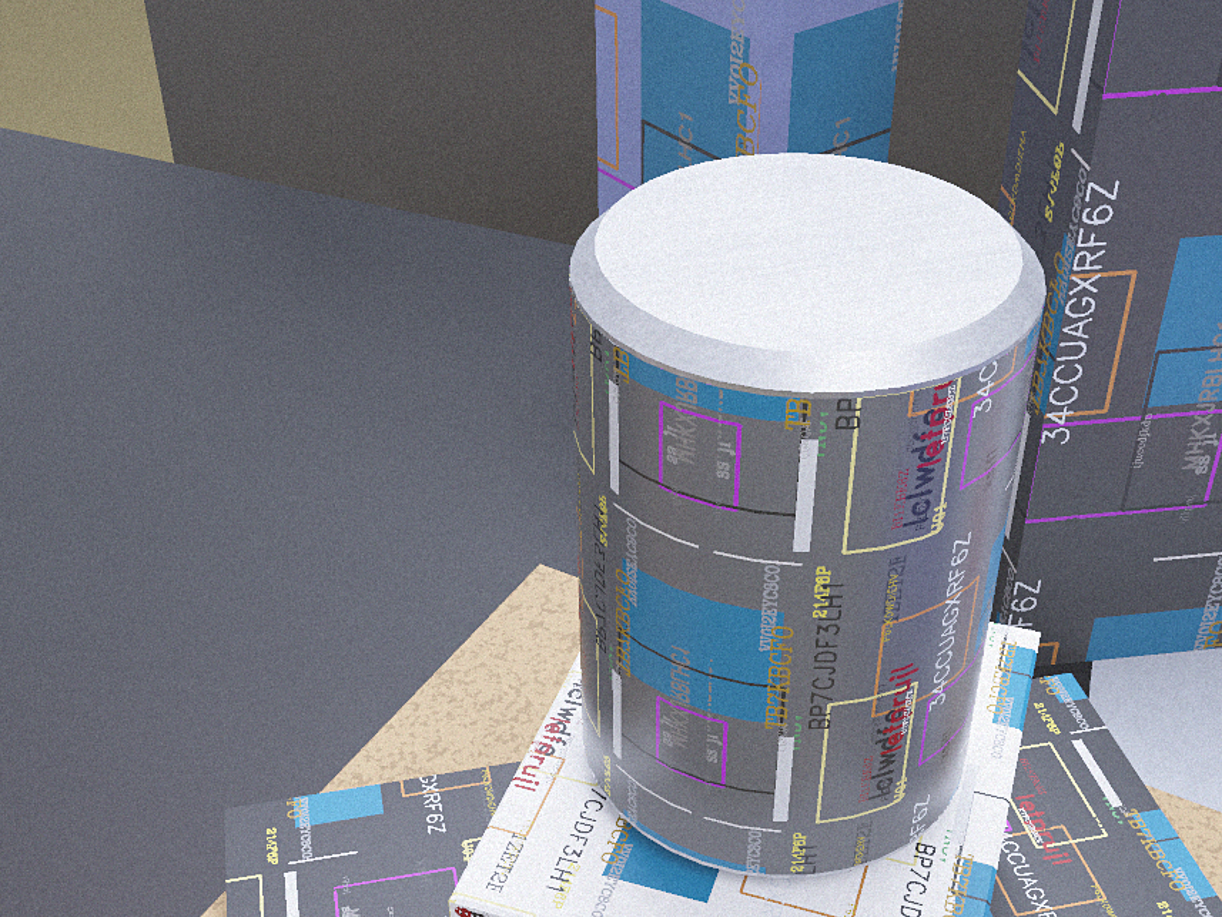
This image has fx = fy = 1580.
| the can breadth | 7 cm |
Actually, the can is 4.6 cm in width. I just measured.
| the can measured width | 4.6 cm |
